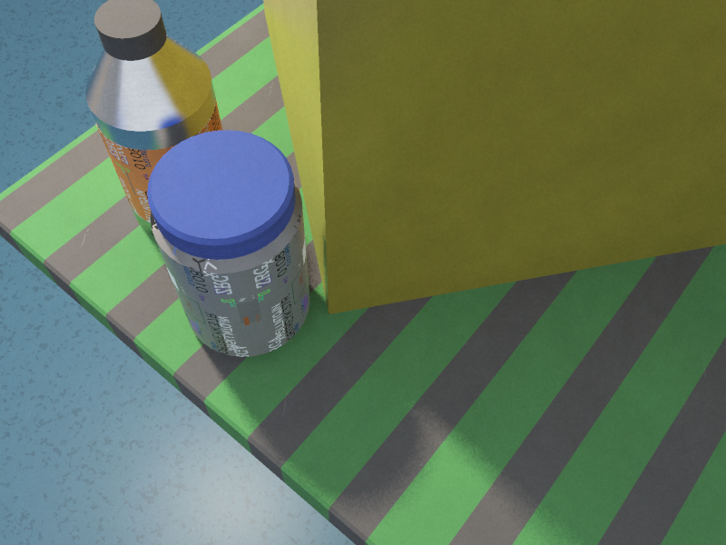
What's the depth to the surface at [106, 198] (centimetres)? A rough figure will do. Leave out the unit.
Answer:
45
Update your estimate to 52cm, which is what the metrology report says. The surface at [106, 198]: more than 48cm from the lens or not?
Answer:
Yes
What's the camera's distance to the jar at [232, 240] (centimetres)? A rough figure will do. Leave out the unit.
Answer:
35
